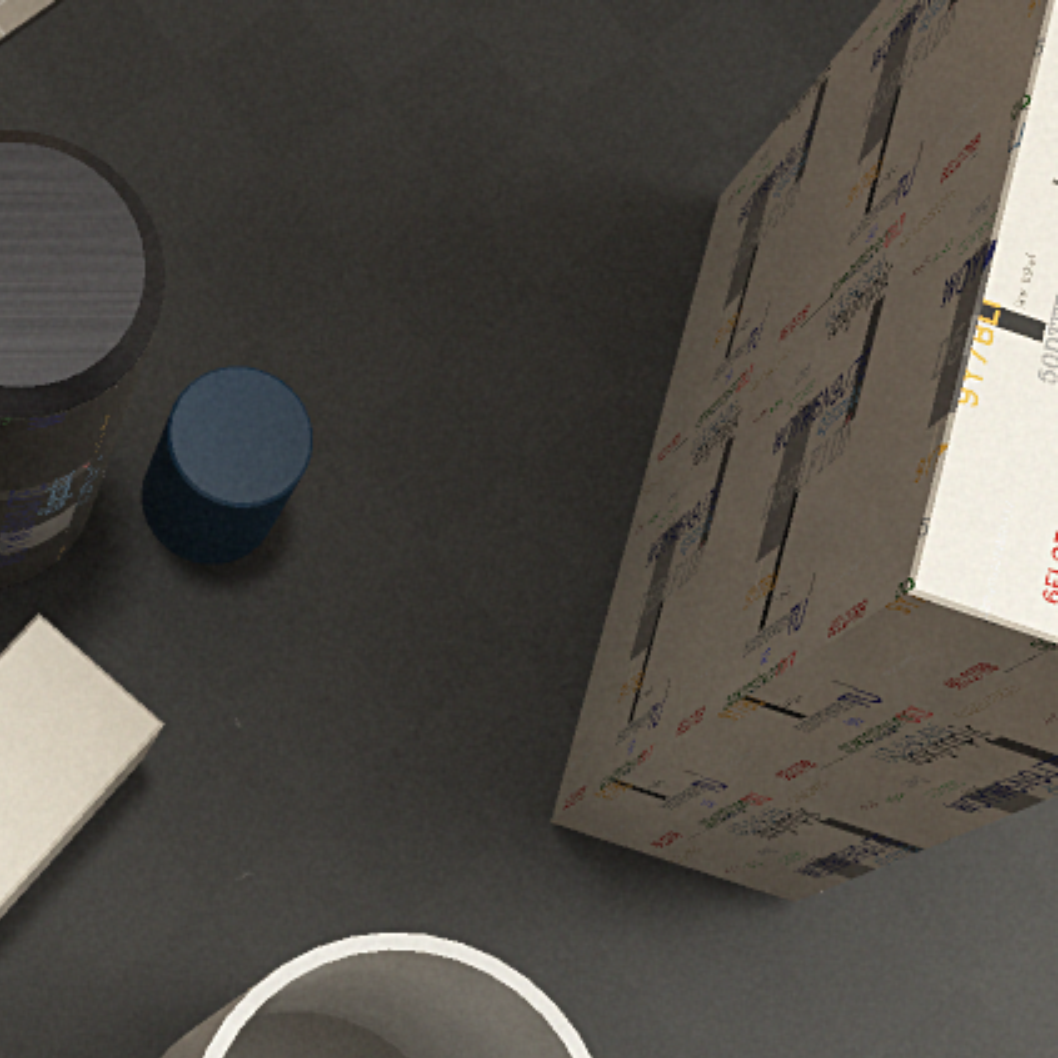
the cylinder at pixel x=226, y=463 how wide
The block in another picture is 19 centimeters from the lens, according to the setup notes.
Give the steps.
Distance from the camera ~ 57.8 cm
Edge pixels: (162, 434), (288, 496)
Size in pixels = sqrt((288 - 162)**2 + (496 - 434)**2) = 140 px
Focal length ~ 2840 px
Real size = distance from the camera * size in pixels / focal length = 57.8 * 140 / 2840 = 2.8 cm
